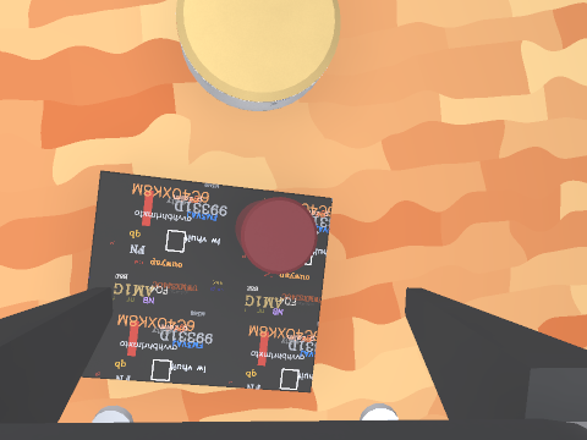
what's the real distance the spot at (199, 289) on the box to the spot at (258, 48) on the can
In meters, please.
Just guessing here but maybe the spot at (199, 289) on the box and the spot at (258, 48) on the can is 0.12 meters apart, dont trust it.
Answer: The 3D distance between the spot at (199, 289) on the box and the spot at (258, 48) on the can comes to 0.126 meters.
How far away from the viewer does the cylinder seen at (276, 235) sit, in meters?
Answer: The cylinder seen at (276, 235) sits 0.202 meters from the camera.
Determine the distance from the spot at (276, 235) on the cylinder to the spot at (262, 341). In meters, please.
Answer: Taking depth into account, the spot at (276, 235) on the cylinder and the spot at (262, 341) are 0.097 meters apart.
